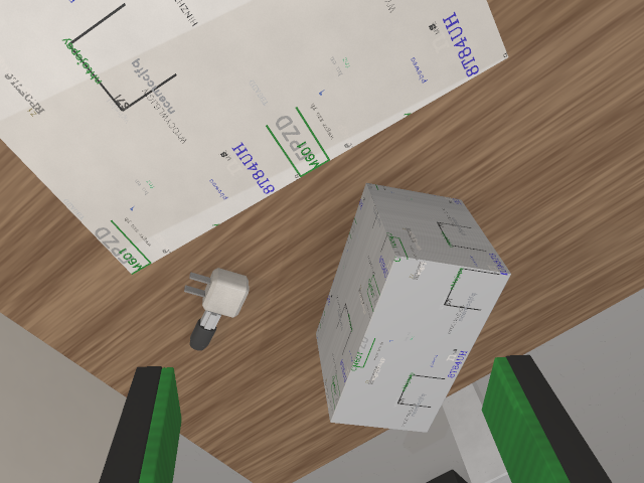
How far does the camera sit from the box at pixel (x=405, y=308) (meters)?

0.345 m

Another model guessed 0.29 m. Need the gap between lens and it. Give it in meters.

0.345 m

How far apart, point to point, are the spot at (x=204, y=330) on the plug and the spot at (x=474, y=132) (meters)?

0.243 m

